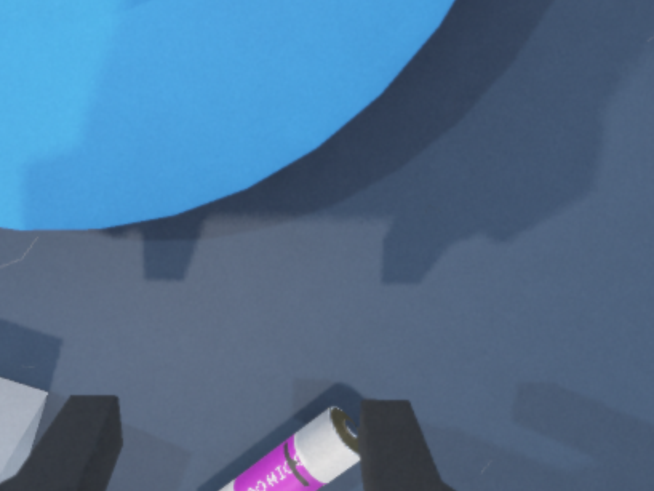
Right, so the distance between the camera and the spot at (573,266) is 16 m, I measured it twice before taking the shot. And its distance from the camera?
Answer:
I think there's been a mix-up: it looks like 15.8 centimeters, not 16 m.
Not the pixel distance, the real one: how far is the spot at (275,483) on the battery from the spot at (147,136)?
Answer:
9 centimeters
